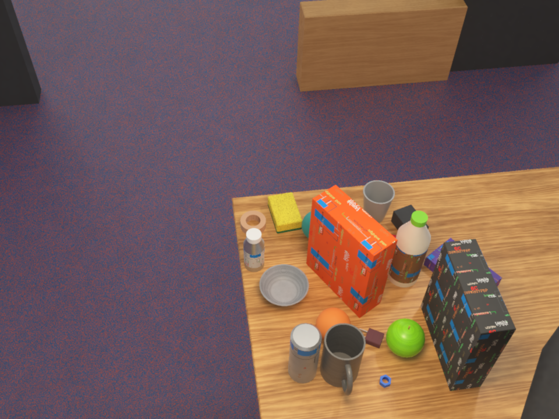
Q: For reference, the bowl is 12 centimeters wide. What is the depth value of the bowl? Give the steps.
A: Actual span = 12.0 cm (as stated)
Endpoints: (259, 285), (308, 285)
Span in pixels = 308 - 259 = 49 px
Focal length ≈ 630 px
Depth = focal length · actual span / span in pixels = 630 · 12.0 / 49 = 154.3 cm
